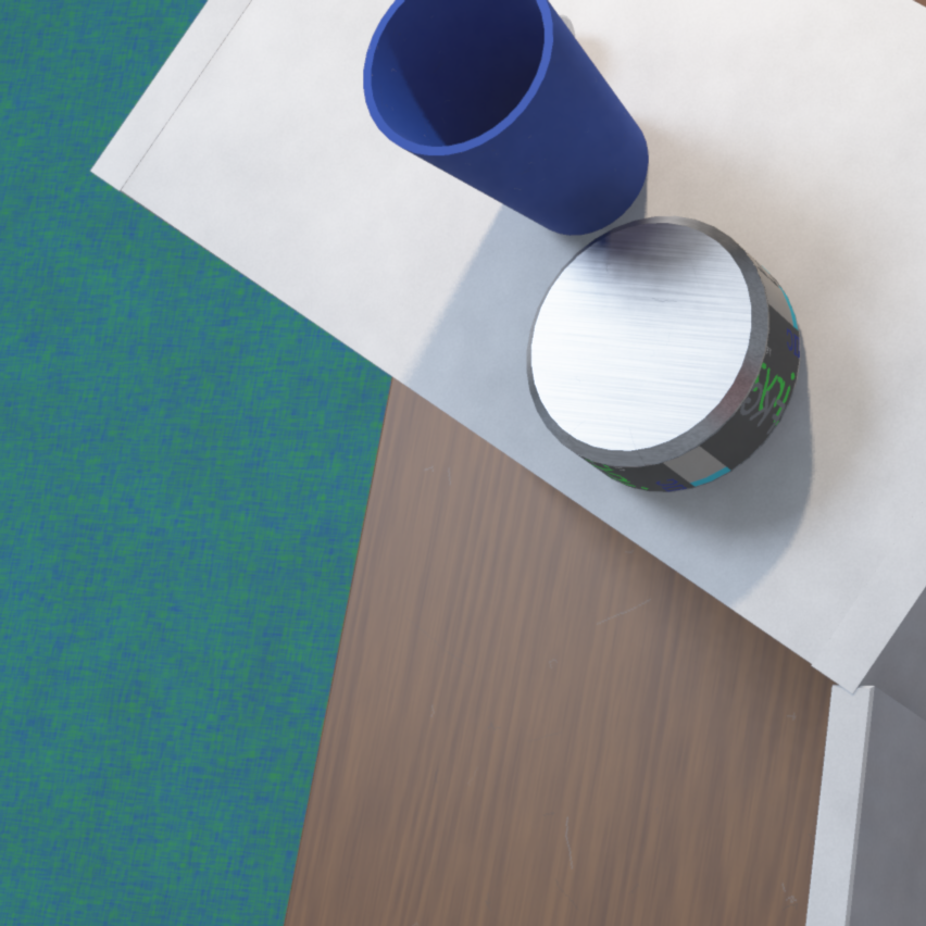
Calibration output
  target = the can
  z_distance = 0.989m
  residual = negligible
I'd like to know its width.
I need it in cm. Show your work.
Distance from the camera ≈ 98.9 cm, as given
Edges: (556, 276), (772, 431)
Size in the image = √((772 − 556)² + (431 − 276)²) = 266 px
Focal length ≈ 3090 px
Physical size = distance from the camera × size in the image / focal length = 98.9 × 266 / 3090 = 8.5 cm
